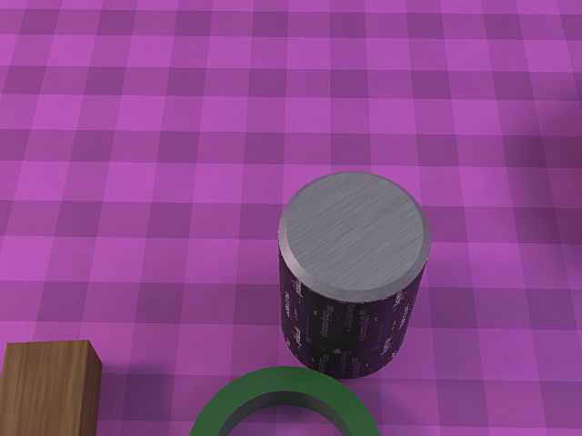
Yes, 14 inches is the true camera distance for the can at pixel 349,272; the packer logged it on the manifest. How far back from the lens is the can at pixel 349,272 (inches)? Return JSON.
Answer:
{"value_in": 14}
